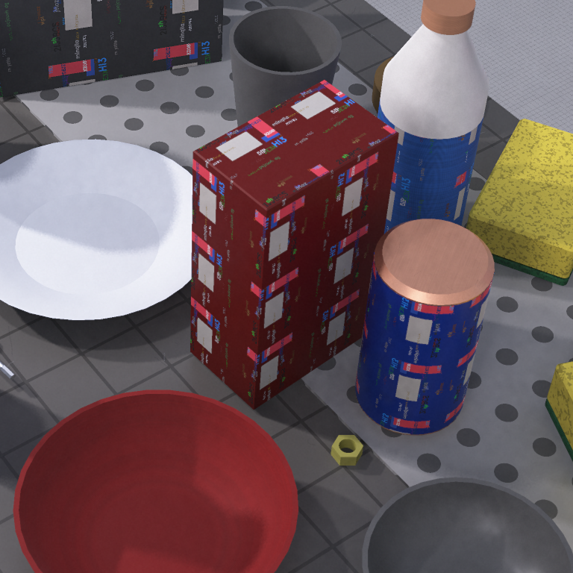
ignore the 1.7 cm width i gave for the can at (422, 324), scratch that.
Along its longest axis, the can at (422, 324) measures 13.2 cm.
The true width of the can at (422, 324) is 6.4 cm.
